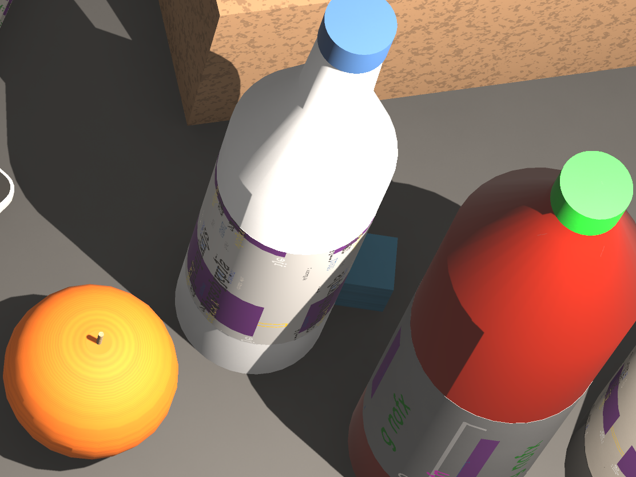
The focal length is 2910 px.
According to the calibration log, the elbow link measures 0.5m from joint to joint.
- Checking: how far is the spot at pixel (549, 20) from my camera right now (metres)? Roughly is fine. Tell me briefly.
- Around 1.5m.
